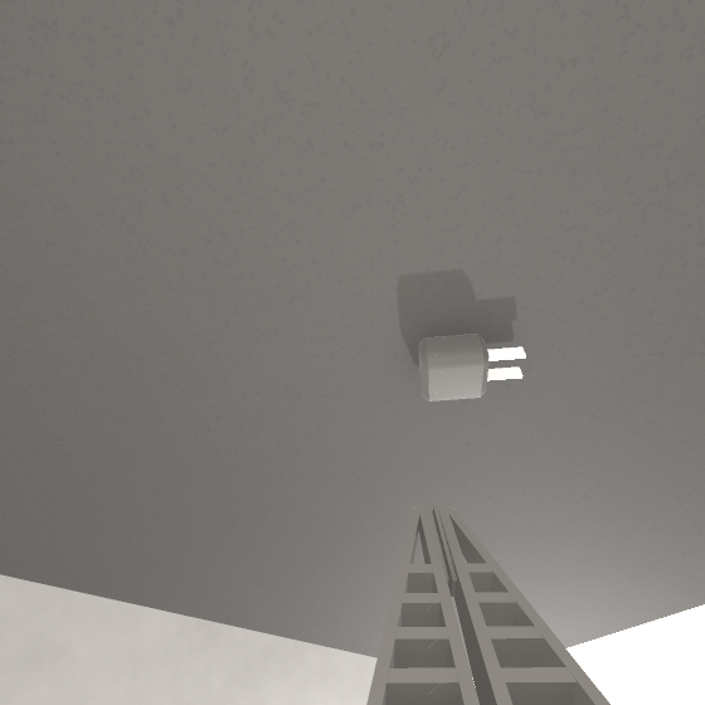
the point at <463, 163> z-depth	16 centimetres
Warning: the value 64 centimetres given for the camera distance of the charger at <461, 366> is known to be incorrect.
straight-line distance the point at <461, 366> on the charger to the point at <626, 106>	11 centimetres
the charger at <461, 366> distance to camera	20 centimetres
